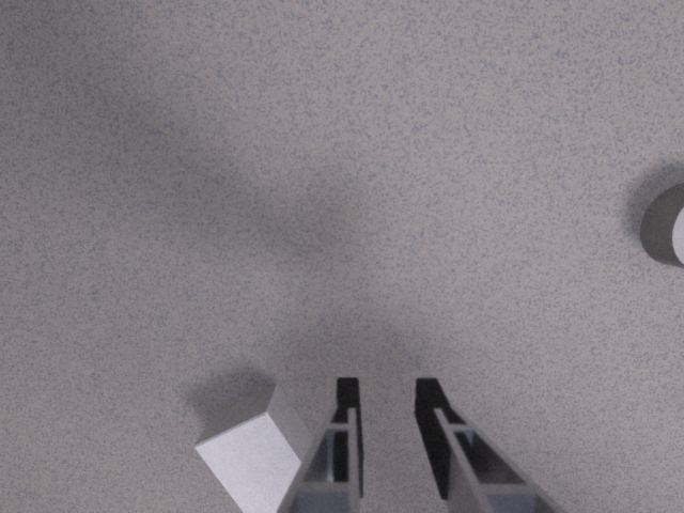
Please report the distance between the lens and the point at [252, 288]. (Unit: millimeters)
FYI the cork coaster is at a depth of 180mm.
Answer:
198 mm
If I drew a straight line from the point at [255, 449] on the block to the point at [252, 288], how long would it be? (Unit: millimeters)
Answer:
100 mm
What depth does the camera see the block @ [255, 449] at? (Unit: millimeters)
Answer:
188 mm
